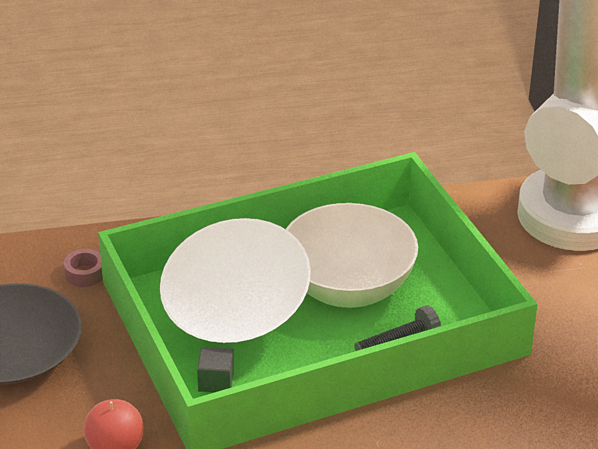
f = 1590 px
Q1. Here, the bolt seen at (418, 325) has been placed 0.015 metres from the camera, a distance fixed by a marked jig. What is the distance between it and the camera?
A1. That 0.015 metres doesn't fit this picture. I'd estimate 1.8 metres.

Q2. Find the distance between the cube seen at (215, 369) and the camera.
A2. 1.7 metres

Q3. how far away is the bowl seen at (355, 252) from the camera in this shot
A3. 1.9 metres

